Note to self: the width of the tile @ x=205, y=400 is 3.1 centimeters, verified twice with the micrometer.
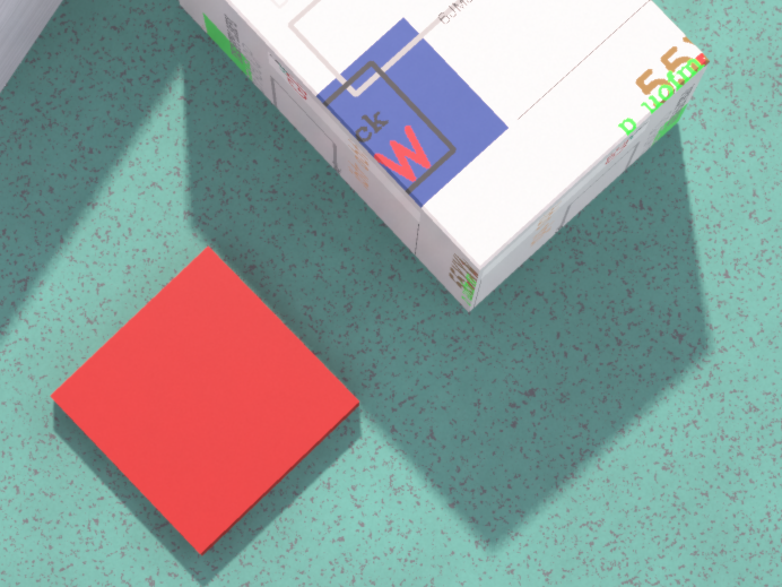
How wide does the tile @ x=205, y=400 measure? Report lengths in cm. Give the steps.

Real size ≈ 3.1 cm (from the question)
There's nothing to calculate: the width is 3.1 cm.
